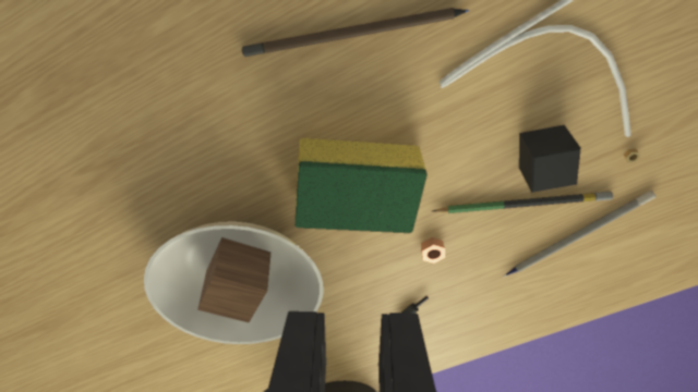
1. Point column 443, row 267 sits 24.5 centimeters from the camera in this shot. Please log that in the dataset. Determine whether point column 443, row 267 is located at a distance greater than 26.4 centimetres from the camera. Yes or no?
no
